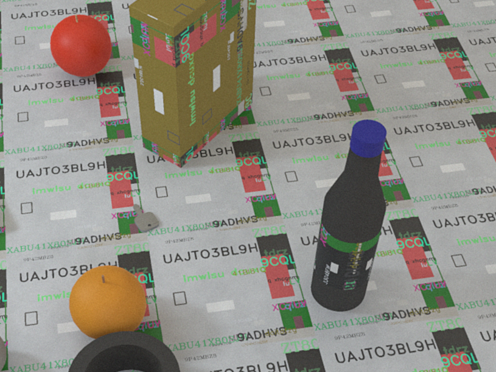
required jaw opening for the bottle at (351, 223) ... 6 cm
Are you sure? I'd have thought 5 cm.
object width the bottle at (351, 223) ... 6 cm
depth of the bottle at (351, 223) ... 76 cm
